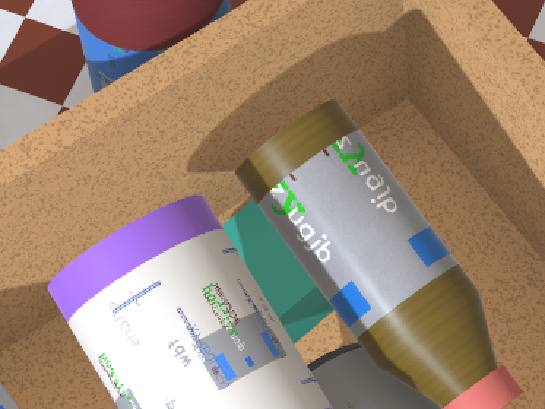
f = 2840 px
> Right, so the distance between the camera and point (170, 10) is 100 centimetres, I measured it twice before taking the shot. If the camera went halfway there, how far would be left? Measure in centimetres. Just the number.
50
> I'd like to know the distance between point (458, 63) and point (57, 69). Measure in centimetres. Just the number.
18
